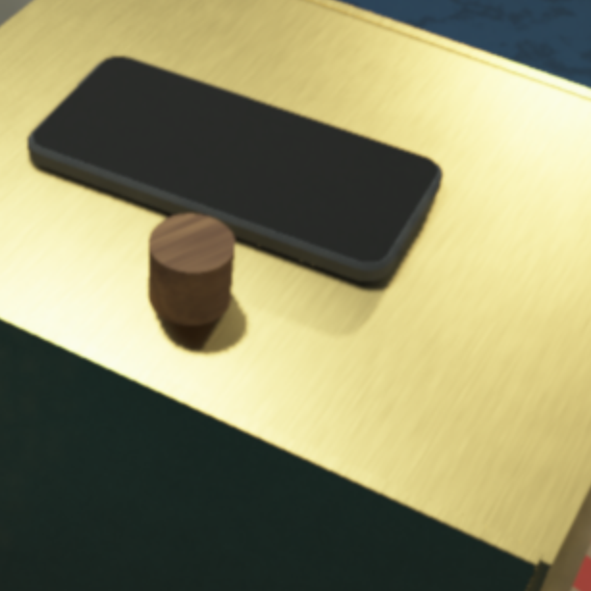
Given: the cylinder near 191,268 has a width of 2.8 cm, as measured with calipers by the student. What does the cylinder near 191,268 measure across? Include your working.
Physical size = 2.8 cm (as stated)
So the width is 2.8 cm.
